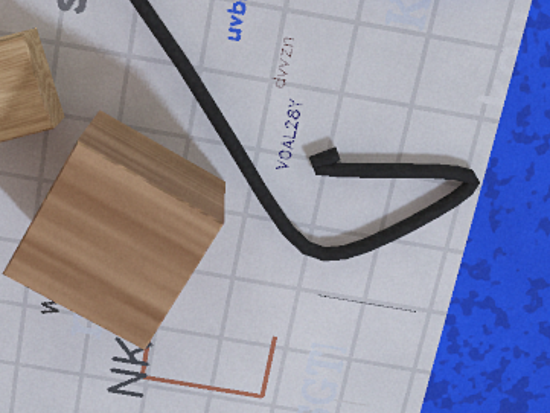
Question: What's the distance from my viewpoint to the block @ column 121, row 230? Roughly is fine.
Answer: Approximately 9 inches.

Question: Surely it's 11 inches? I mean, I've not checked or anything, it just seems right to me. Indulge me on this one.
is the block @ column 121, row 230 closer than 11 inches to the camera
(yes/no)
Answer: Yes.

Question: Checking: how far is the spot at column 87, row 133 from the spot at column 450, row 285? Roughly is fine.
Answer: Approximately 5 inches.

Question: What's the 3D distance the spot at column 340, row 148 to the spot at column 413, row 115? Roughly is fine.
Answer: Approximately 1 inch.

